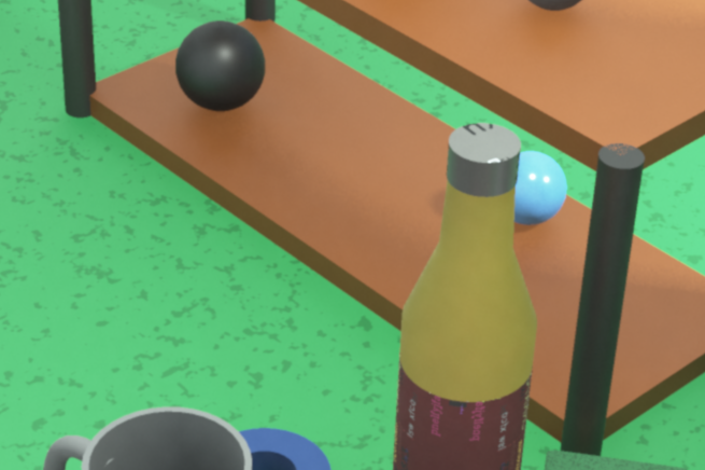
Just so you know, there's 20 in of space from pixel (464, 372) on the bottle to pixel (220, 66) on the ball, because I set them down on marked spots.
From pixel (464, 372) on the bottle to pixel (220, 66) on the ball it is 20 in.
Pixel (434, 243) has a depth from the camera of 54.7 in.
